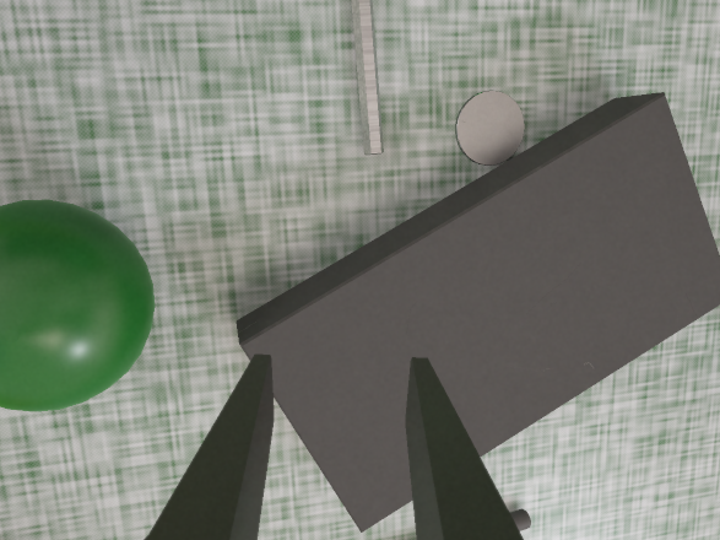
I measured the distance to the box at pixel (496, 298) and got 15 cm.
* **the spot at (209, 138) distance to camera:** 15 cm.
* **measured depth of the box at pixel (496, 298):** 15 cm.
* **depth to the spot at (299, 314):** 14 cm.
